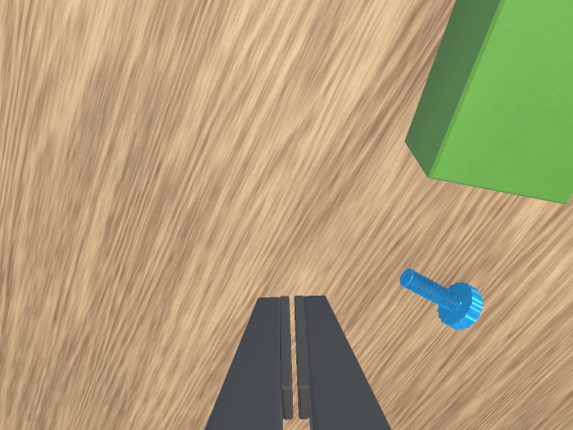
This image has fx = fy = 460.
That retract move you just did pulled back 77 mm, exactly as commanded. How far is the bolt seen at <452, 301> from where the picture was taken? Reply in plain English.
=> The z-distance from the camera to the bolt seen at <452, 301> is 184 mm.
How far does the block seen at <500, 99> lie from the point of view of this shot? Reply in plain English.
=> The z-distance from the camera to the block seen at <500, 99> is 124 mm.
